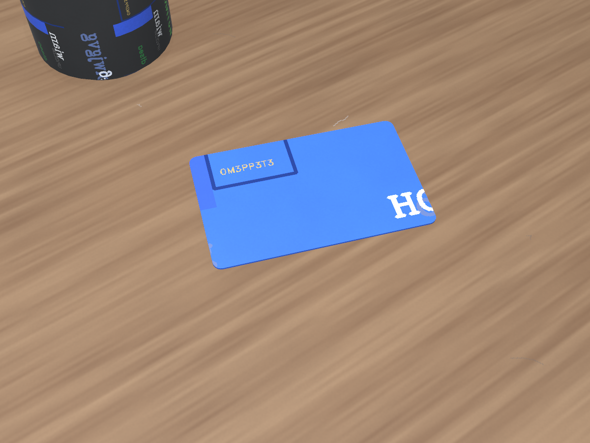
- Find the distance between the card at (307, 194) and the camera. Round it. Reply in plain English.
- The distance from the camera to the card at (307, 194) is 27 cm.
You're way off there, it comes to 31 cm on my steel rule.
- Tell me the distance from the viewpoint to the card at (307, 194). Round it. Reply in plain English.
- The range from the camera to the card at (307, 194) is 31 cm.
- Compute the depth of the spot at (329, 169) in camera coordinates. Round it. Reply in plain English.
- Along the camera's viewing axis, the spot at (329, 169) is 32 cm out.
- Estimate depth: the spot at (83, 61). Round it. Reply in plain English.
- The range from the camera to the spot at (83, 61) is 33 cm.
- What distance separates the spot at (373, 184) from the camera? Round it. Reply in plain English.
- The camera is separated from the spot at (373, 184) by 31 cm.
